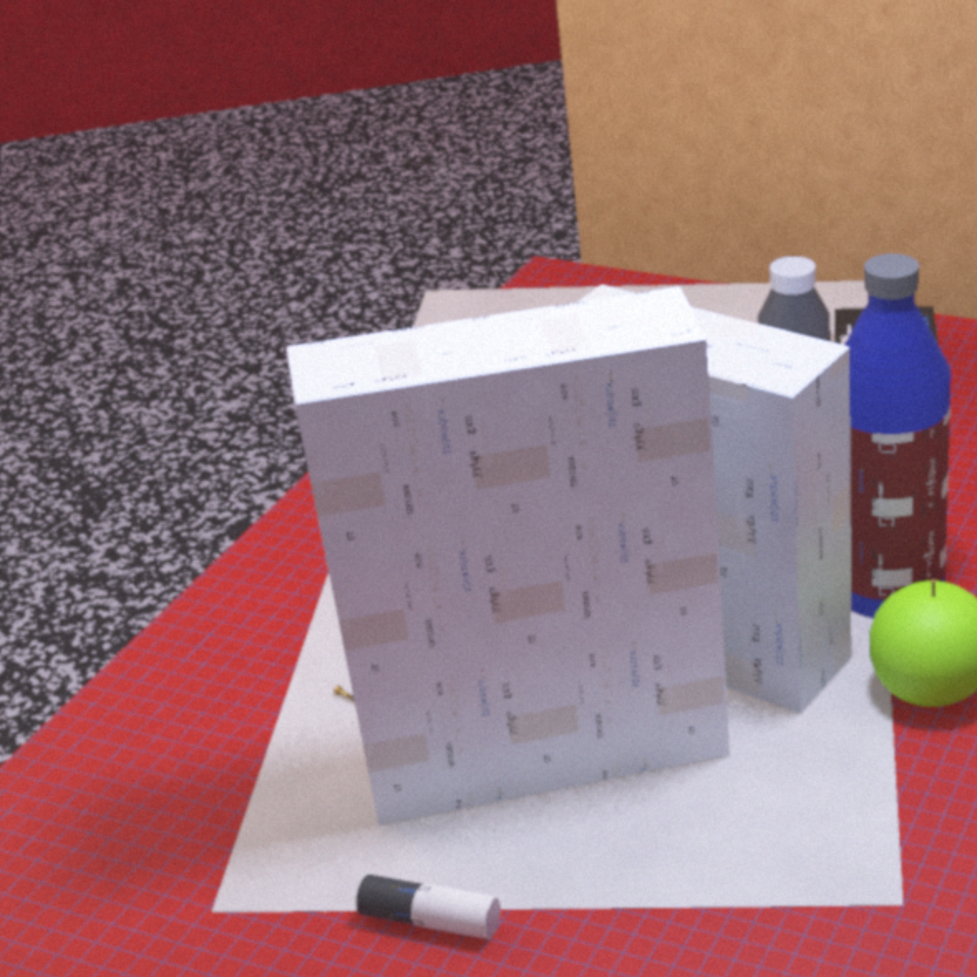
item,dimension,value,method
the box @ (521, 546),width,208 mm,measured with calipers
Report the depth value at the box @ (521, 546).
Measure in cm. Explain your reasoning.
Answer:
True size ≈ 20.8 cm (as stated)
Edges: (332, 586), (715, 522)
Apparent size = sqrt((715 - 332)^2 + (586 - 522)^2) = 388 px
Focal length ≈ 1950 px
Distance = focal length * true size / apparent size = 1950 * 20.8 / 388 = 104.5 cm
